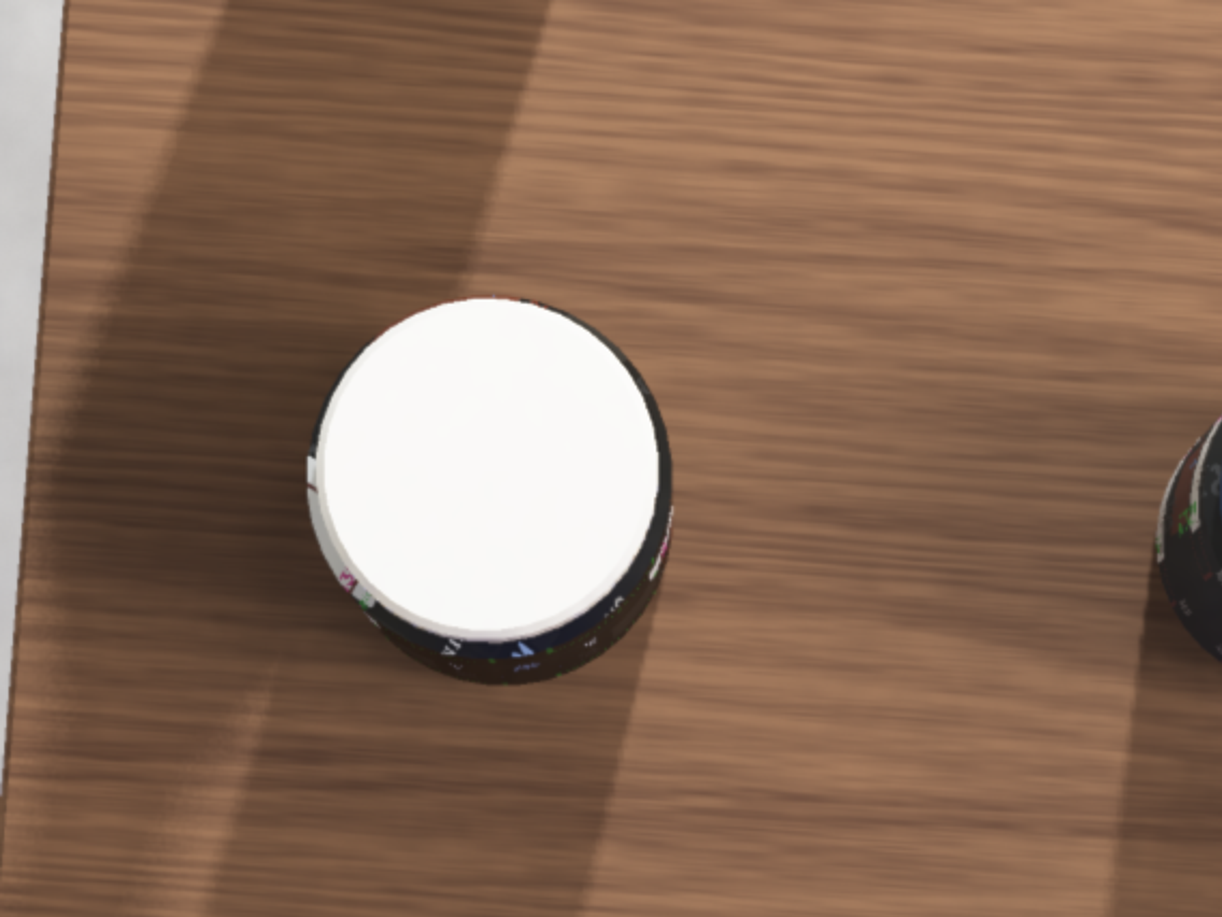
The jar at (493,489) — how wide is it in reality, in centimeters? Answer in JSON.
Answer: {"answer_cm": 8.5}
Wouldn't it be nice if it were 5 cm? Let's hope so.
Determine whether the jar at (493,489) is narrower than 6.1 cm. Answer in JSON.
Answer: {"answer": false}
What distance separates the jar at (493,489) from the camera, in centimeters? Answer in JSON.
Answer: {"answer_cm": 118.8}
